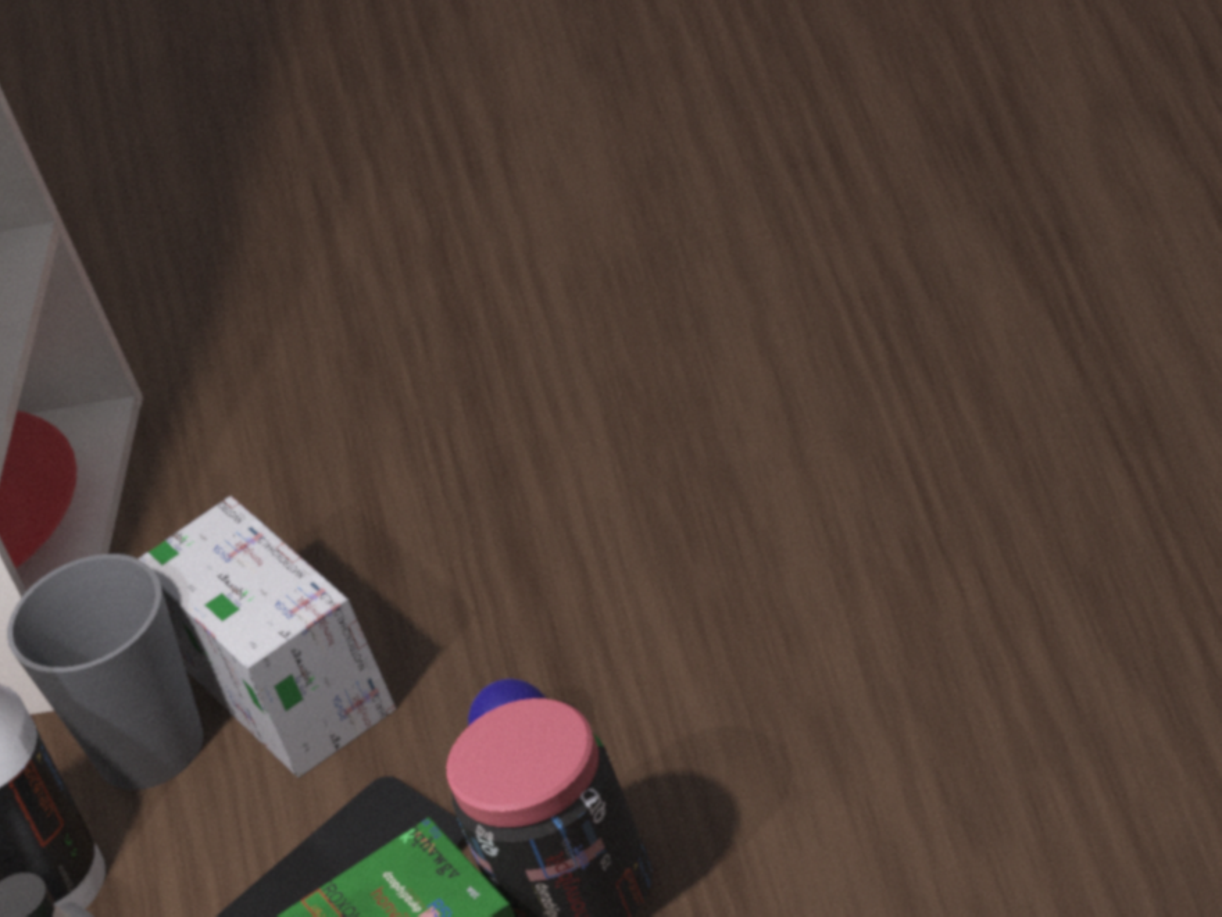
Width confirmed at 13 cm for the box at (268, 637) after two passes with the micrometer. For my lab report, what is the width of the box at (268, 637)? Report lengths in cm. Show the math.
Real size = 13.0 cm (as stated)
So the width is 13.0 cm.
